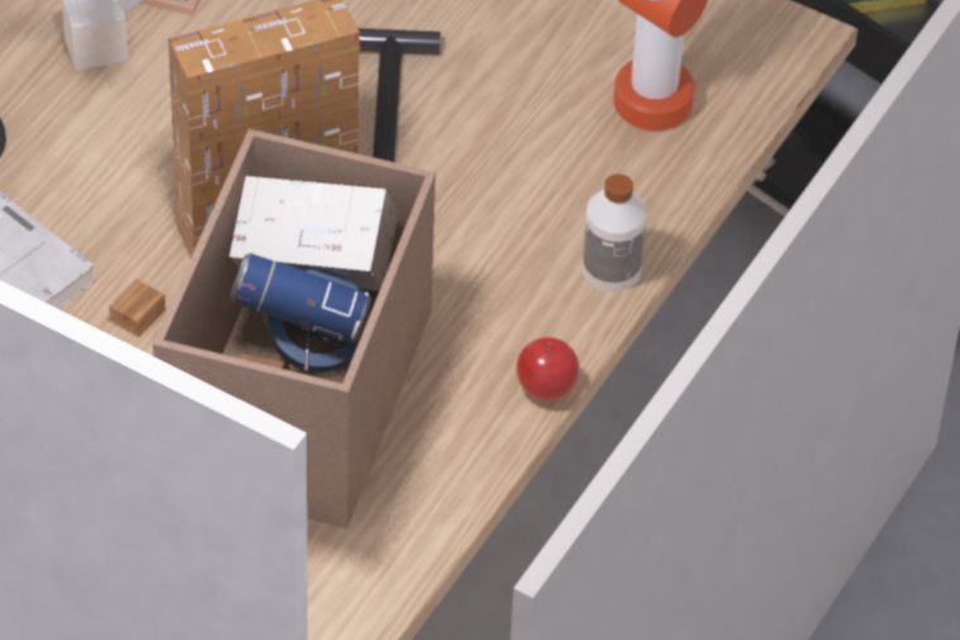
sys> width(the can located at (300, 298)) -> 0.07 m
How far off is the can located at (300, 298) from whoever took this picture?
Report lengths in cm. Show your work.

True size = 7.0 cm (given)
Edges: (292, 323), (309, 273)
Apparent size = sqrt((309 - 292)**2 + (323 - 273)**2) = 53 px
Focal length ~ 3740 px
Depth = focal length * true size / apparent size = 3740 * 7.0 / 53 = 494.0 cm
